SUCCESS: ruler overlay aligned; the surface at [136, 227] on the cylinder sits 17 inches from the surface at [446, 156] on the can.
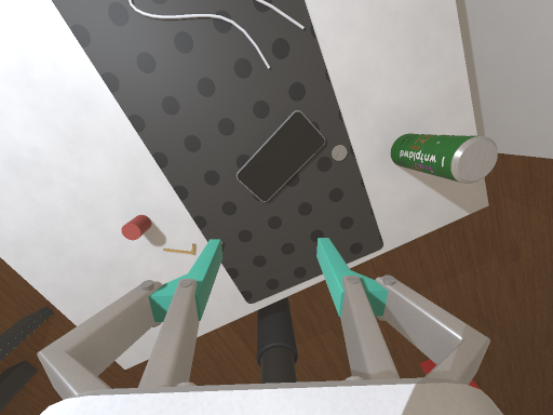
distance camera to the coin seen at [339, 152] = 14.4 inches
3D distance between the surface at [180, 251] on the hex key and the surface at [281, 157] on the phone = 9.6 inches
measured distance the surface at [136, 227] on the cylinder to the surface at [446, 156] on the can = 17 inches
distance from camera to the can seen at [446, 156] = 10.2 inches
